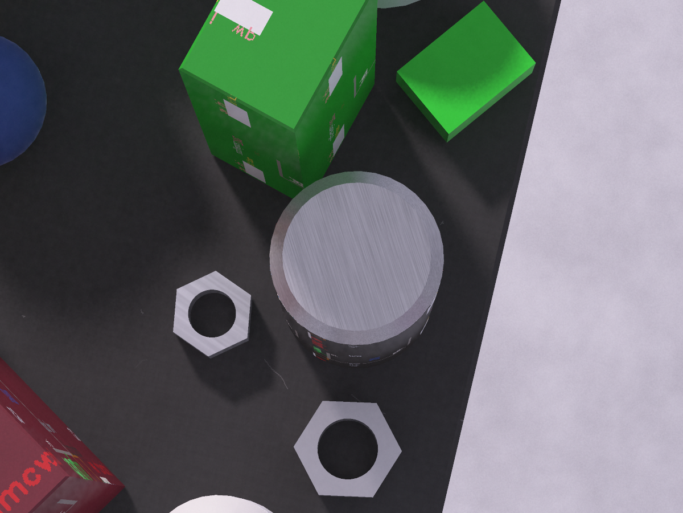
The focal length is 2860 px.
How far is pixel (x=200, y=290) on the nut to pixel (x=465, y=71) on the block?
About 4.7 inches apart.
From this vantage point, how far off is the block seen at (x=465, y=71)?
Somewhere near 38.7 inches.
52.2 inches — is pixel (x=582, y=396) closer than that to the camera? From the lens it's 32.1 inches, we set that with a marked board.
Yes.
